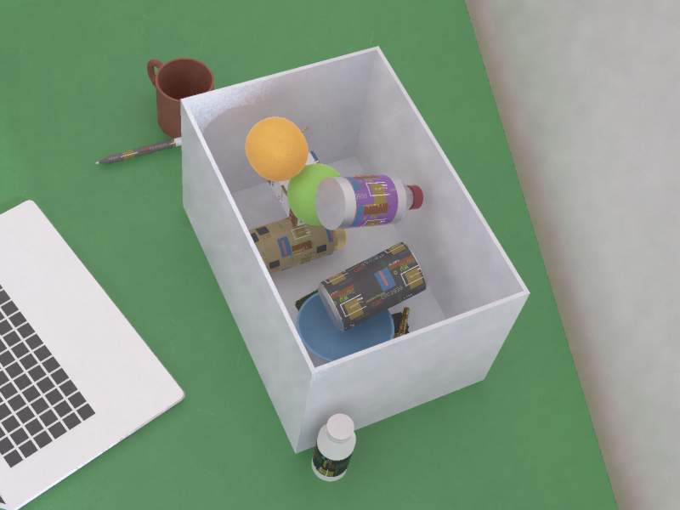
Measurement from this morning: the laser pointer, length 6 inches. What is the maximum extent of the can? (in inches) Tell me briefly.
It's 5 inches long.
